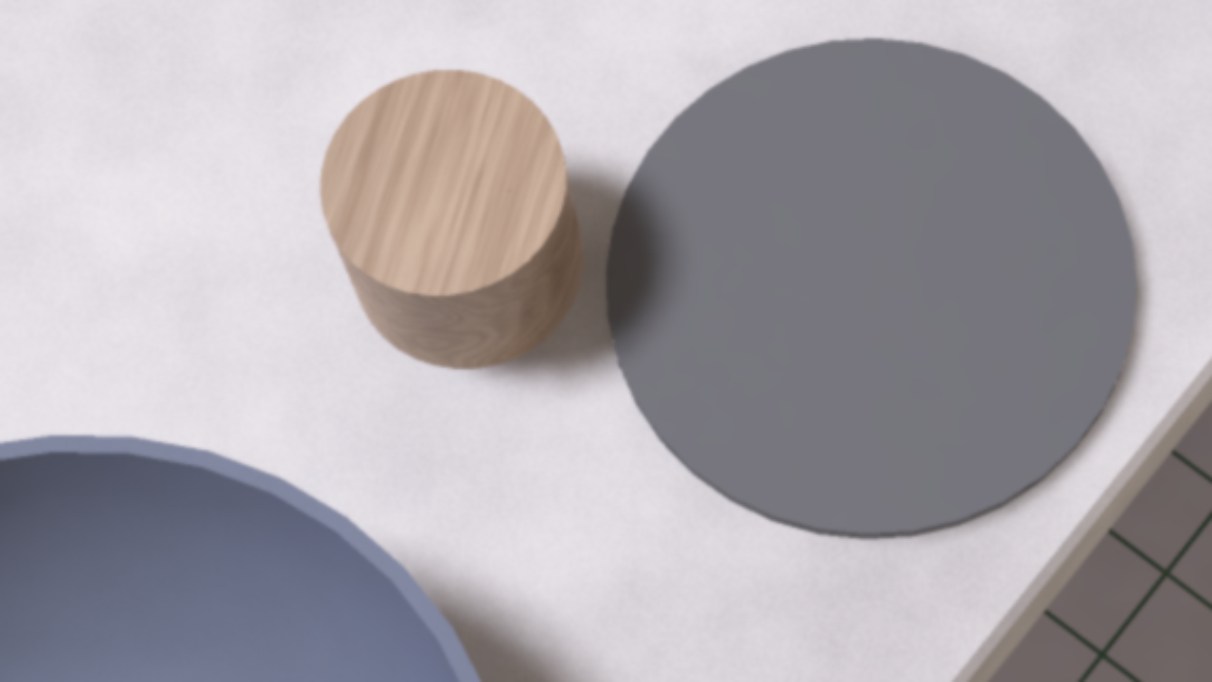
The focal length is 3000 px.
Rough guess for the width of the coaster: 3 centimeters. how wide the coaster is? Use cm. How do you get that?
Distance ≈ 56.2 cm
Edges: (607, 289), (1134, 289)
Size in pixels = 1134 − 607 = 527 px
Physical size = distance × size in pixels / focal length = 56.2 × 527 / 3000 = 9.9 cm
